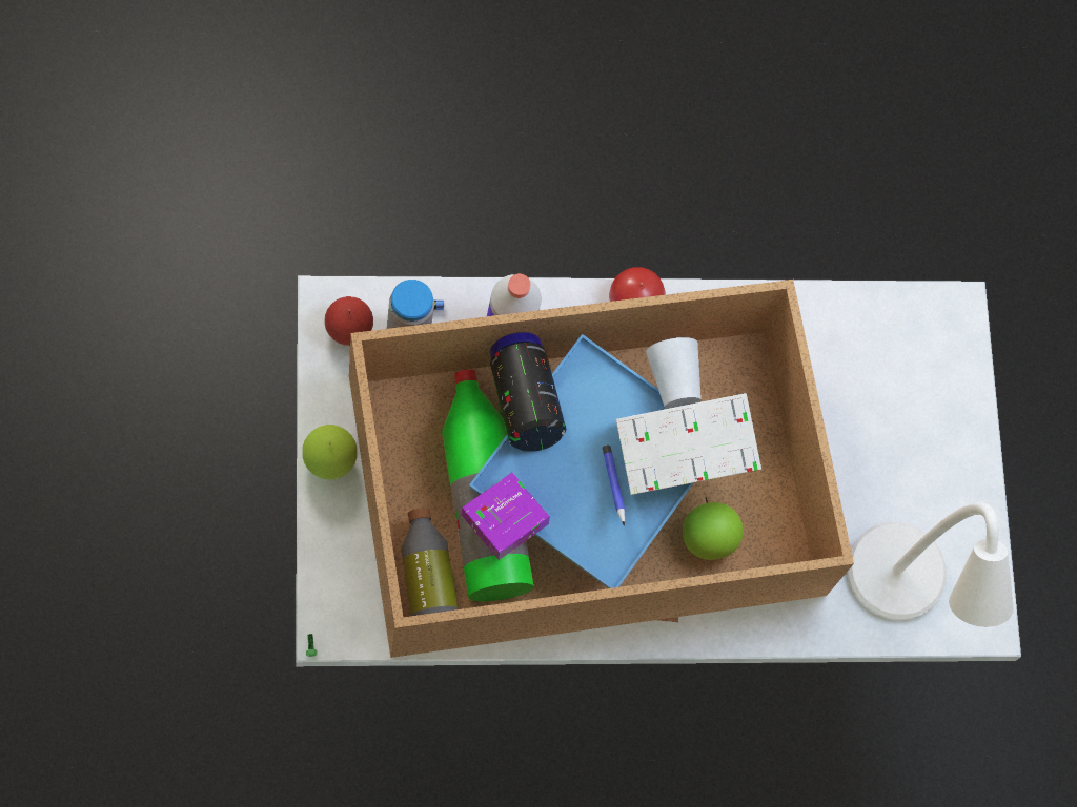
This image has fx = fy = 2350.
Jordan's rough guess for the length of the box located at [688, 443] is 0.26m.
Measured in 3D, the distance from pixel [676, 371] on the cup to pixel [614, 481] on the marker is 0.17m.
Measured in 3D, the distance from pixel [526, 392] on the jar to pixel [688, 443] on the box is 0.22m.
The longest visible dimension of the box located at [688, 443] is 0.17m.
